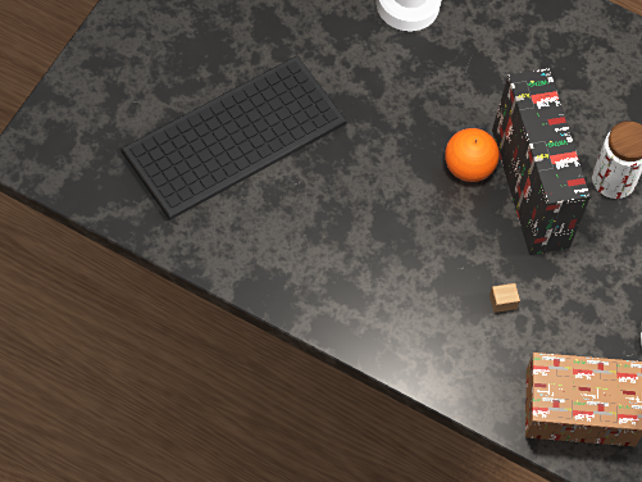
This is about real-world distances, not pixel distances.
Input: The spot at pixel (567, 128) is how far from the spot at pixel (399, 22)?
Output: roughly 0.36 m
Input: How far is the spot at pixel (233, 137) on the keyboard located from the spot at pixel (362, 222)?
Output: roughly 0.22 m
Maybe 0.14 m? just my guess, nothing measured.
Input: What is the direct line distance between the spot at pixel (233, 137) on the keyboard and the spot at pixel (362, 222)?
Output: roughly 0.22 m
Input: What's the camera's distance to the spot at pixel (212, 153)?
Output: roughly 2.9 m
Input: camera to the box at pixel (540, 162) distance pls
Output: roughly 2.77 m
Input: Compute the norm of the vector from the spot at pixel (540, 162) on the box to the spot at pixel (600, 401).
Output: roughly 0.33 m
